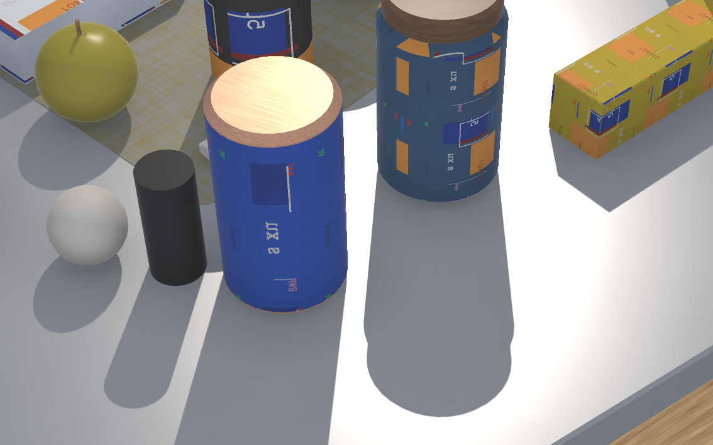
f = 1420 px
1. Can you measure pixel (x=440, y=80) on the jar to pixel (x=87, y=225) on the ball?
19.6 cm
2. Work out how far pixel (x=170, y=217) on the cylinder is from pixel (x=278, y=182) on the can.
7.7 cm
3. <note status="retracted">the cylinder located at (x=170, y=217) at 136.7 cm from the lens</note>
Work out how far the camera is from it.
71.3 cm
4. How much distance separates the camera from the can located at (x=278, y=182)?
66.4 cm
